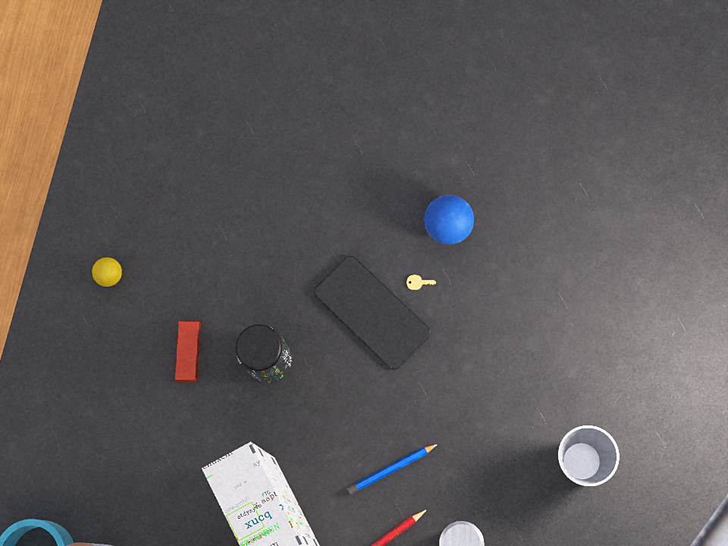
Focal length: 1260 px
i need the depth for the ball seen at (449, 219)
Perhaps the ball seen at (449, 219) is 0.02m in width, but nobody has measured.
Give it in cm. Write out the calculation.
Physical size ≈ 6.4 cm
Edge pixels: (431, 236), (466, 202)
Size in pixels = √((466 - 431)² + (236 - 202)²) = 49 px
Depth = focal length · physical size / size in pixels = 1260 · 6.4 / 49 = 164.6 cm
